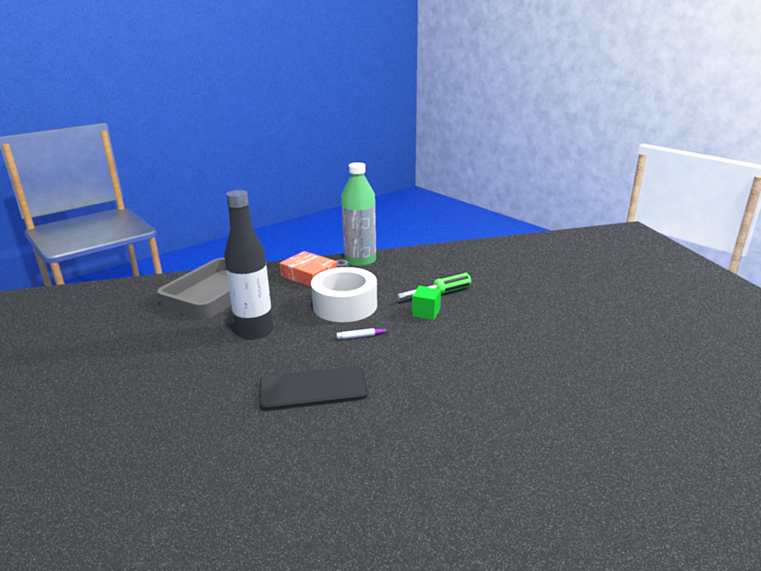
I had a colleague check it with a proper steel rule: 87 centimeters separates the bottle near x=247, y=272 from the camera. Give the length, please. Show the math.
Distance ≈ 87.0 cm (from the question)
Edges: (236, 190), (254, 338)
Apparent span = sqrt((254 - 236)^2 + (338 - 190)^2) = 149 px
Focal length ≈ 580 px
True span = distance * apparent span / focal length = 87.0 * 149 / 580 = 22.4 cm
